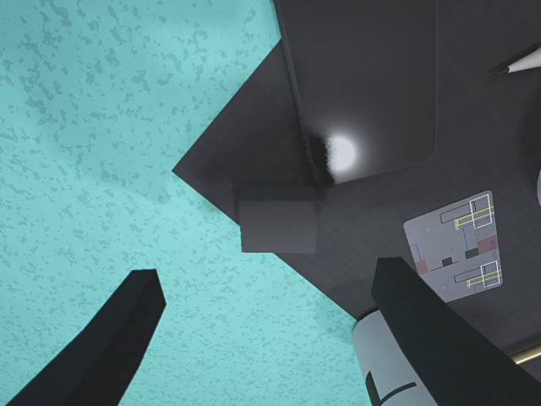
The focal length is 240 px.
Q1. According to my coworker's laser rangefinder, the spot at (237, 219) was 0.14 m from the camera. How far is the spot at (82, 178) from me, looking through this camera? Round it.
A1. Roughly 0.13 m.

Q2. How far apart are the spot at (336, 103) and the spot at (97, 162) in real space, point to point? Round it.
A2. Roughly 0.12 m.

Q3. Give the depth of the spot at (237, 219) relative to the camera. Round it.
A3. 0.14 m.

